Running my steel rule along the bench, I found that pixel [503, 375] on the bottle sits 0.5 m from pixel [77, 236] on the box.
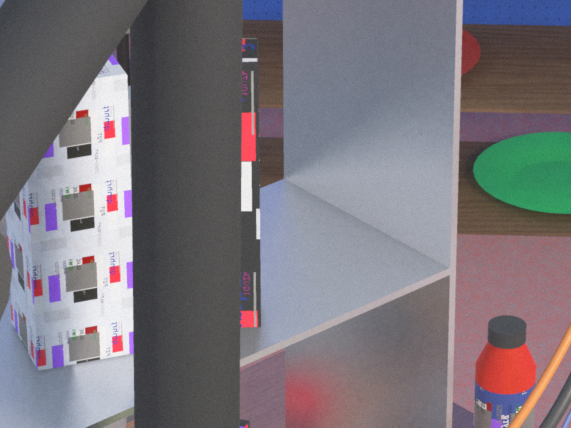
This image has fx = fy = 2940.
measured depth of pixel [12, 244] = 1.93 m
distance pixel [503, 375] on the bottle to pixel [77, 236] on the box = 0.5 m
